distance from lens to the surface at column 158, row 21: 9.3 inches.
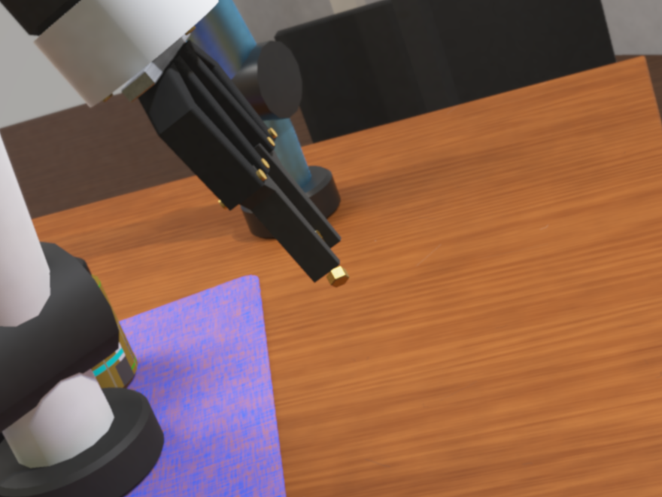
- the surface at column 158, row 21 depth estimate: 9.3 inches
